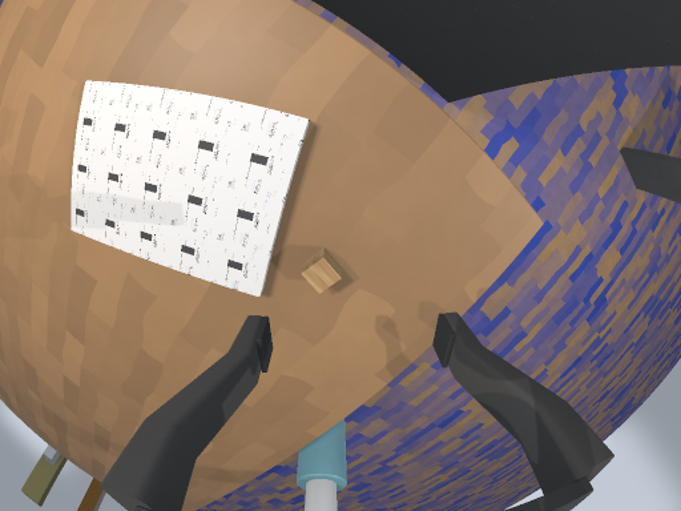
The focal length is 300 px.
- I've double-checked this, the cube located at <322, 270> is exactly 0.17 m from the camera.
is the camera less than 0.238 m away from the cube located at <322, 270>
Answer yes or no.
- Yes
